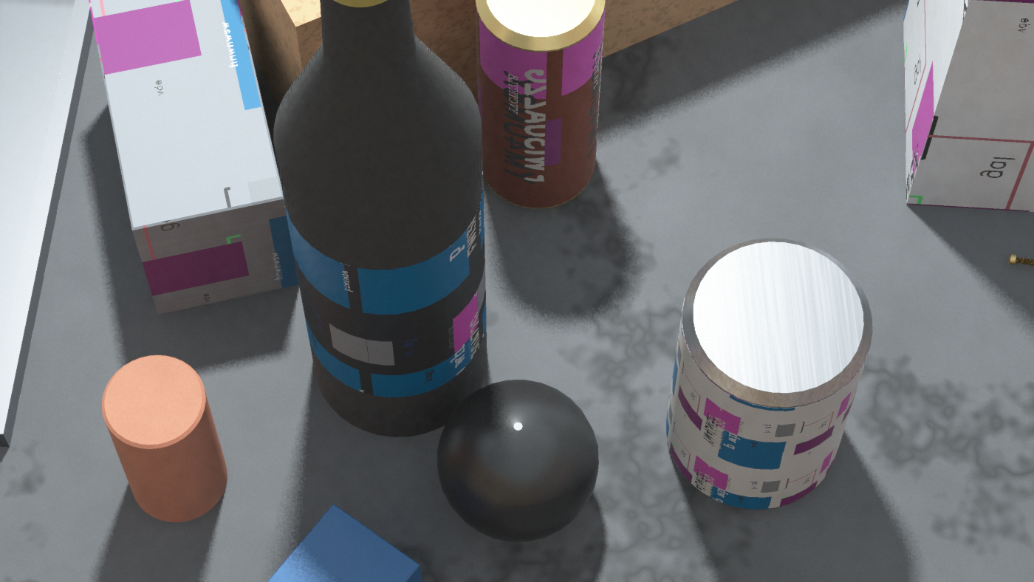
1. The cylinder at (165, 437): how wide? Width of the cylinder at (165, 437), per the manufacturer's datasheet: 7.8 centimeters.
7.8 centimeters
